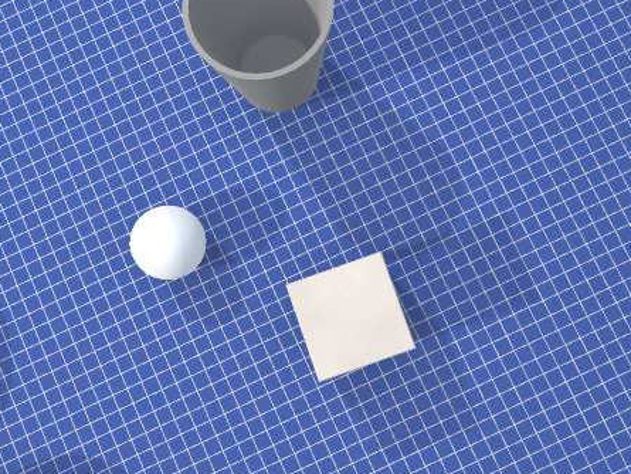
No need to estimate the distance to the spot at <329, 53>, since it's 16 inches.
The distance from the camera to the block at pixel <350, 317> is 13 inches.
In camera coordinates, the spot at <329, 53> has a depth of 16 inches.
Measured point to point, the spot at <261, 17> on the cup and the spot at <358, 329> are 8 inches apart.
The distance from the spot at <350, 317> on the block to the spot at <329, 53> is 7 inches.
